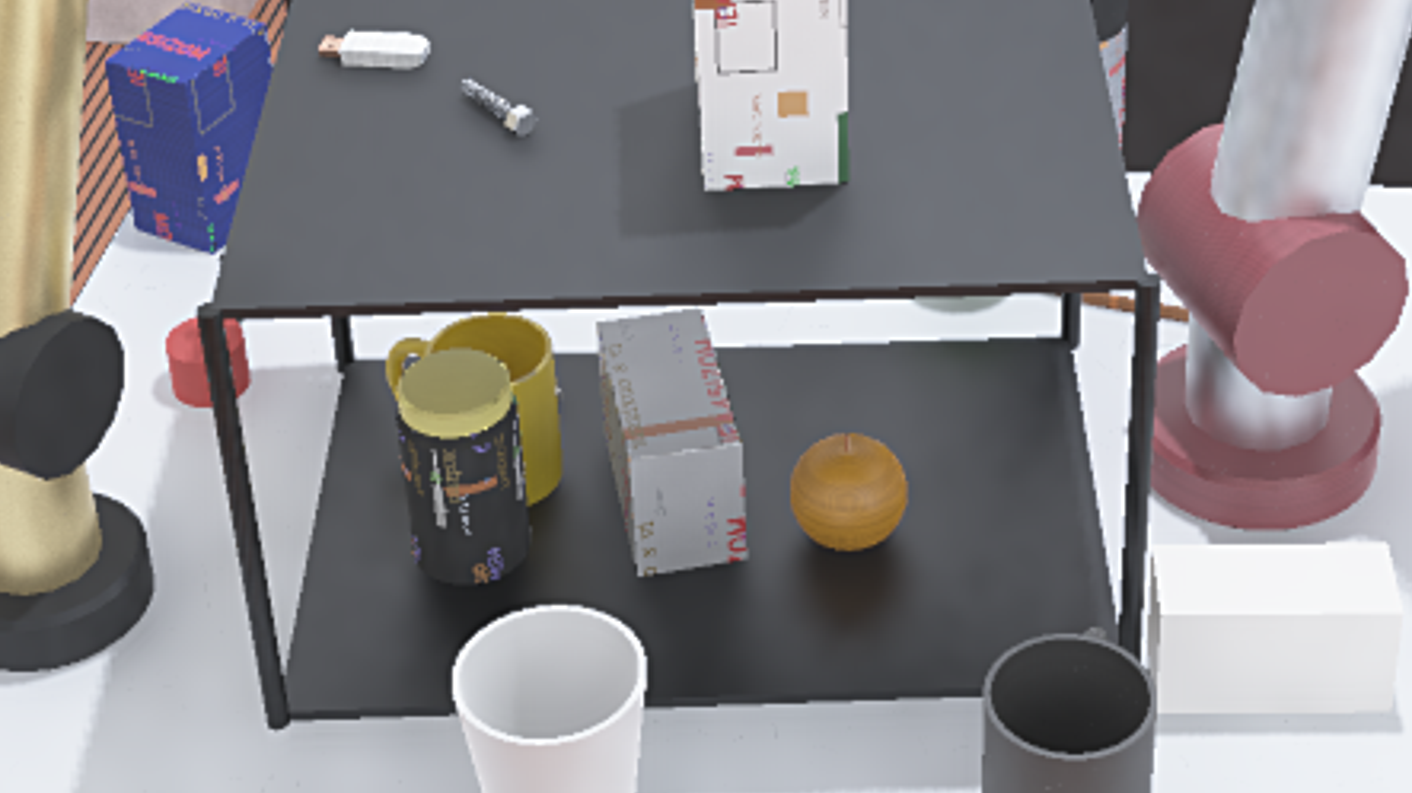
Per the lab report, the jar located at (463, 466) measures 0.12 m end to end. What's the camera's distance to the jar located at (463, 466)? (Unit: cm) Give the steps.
True size = 12.0 cm, as given
Endpoints: (450, 350), (474, 585)
Size in the image = √((474 − 450)² + (585 − 350)²) = 236 px
Focal length ≈ 2780 px
Depth = focal length × true size ÷ size in the image = 2780 × 12.0 ÷ 236 = 141.4 cm
